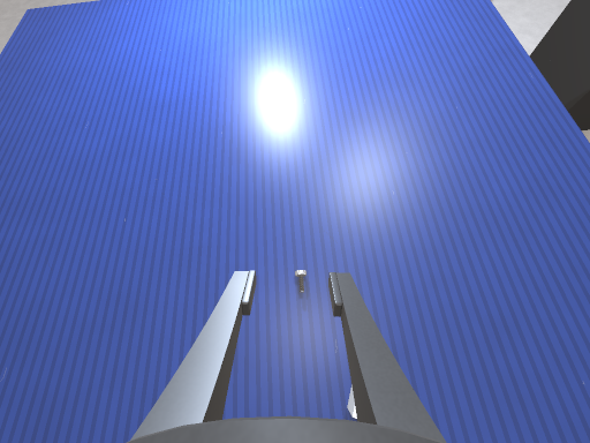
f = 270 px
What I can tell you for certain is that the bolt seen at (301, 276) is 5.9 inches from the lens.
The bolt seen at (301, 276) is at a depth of 5.9 inches.
